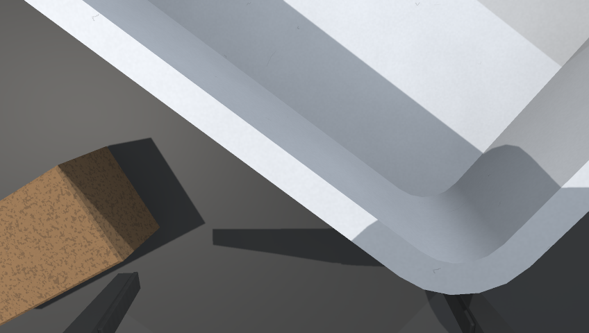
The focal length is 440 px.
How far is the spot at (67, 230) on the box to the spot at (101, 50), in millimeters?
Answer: 63 mm
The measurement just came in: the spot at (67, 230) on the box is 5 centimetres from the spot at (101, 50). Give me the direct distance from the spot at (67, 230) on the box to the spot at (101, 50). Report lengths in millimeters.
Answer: 50 mm
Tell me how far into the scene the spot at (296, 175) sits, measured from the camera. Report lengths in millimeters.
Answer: 76 mm
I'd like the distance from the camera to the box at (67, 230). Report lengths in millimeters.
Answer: 104 mm
